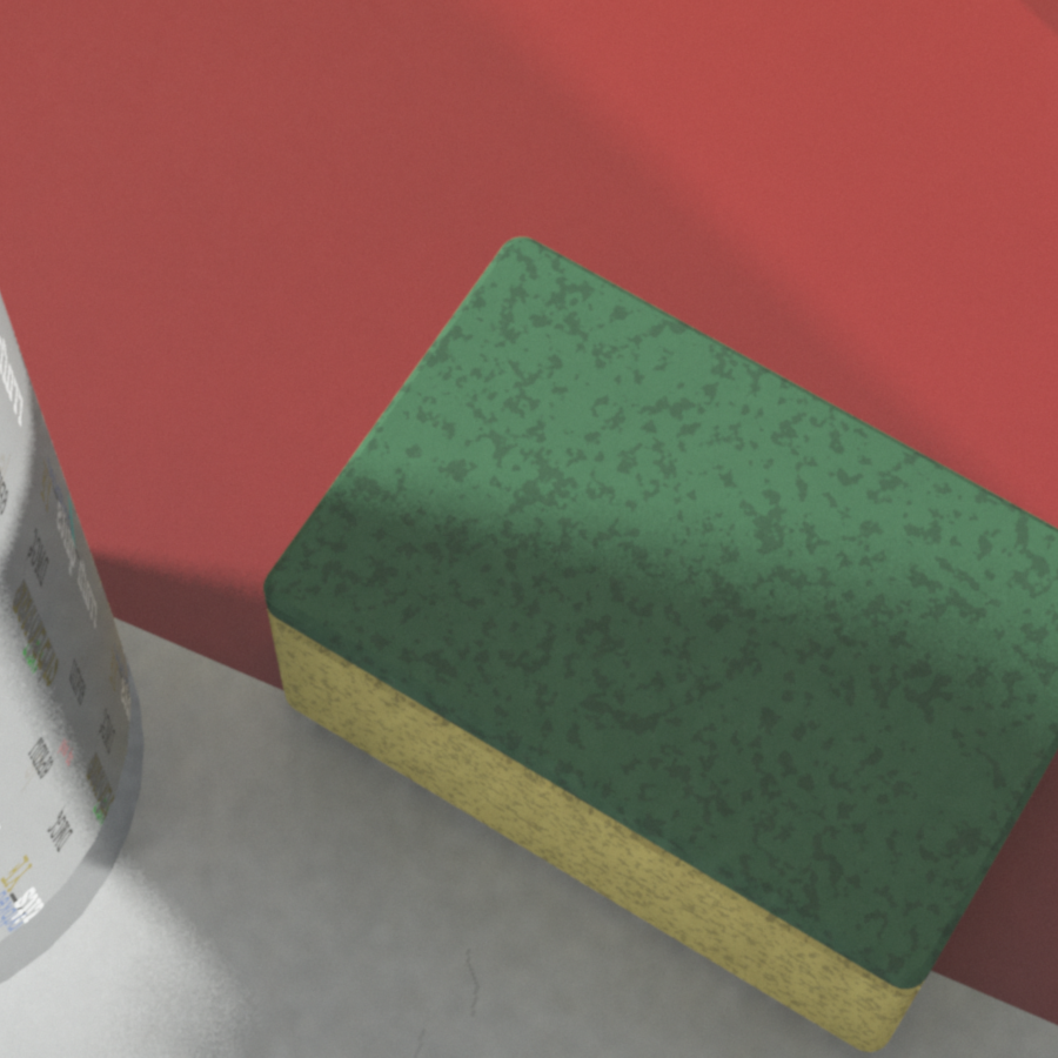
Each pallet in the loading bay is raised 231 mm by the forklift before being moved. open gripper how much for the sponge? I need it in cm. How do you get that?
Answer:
Distance ≈ 32.3 cm
Opposite edges: (366, 437), (1015, 821)
Size in the image = √((1015 − 366)² + (821 − 437)²) = 754 px
Focal length ≈ 2740 px
Actual size = distance × size in the image / focal length = 32.3 × 754 / 2740 = 8.9 cm
